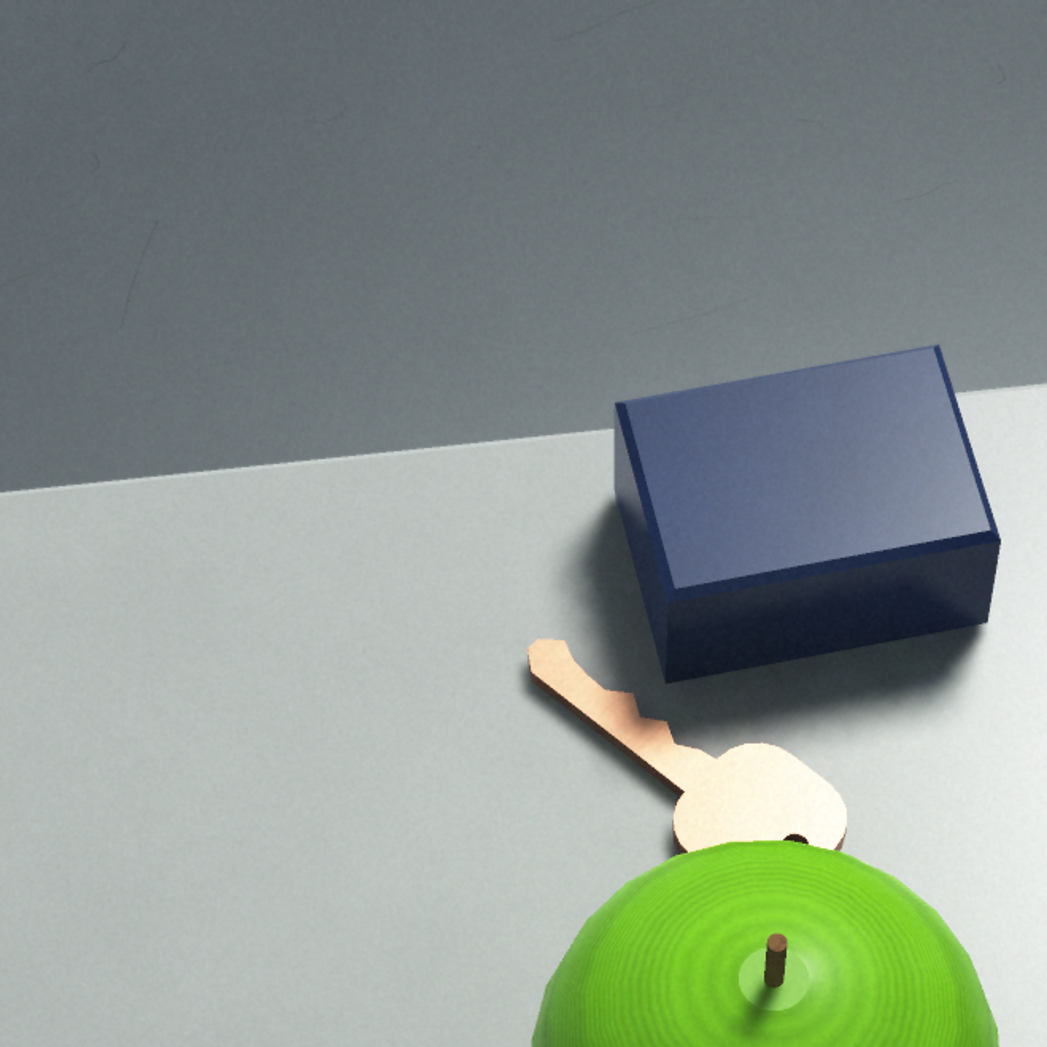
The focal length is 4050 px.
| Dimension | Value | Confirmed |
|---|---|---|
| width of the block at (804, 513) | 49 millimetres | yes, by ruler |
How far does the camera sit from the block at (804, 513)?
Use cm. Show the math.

Actual size = 4.9 cm (as stated)
Endpoints: (629, 545), (980, 478)
Size in pixels = √((980 - 629)² + (545 - 478)²) = 357 px
Distance from the camera = focal length · actual size / size in pixels = 4050 · 4.9 / 357 = 55.6 cm
